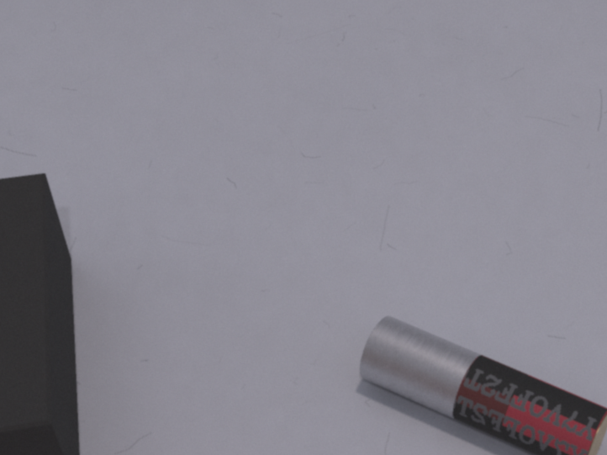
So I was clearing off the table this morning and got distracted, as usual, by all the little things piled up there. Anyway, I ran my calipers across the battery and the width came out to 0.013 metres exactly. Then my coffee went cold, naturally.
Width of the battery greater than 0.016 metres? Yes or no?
no
